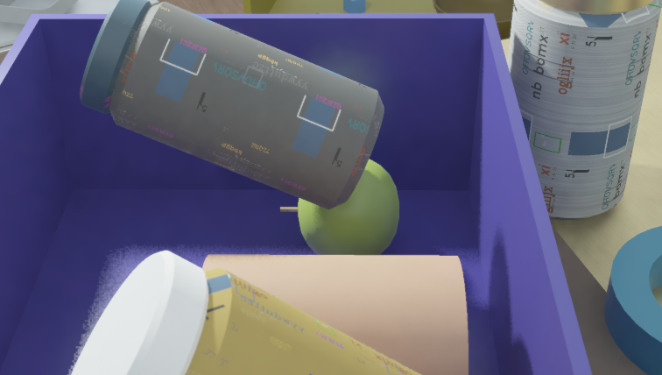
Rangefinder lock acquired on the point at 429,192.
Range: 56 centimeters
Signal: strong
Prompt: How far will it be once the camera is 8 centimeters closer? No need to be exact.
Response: 48 centimeters.

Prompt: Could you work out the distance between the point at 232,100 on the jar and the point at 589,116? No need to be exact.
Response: 19 centimeters.

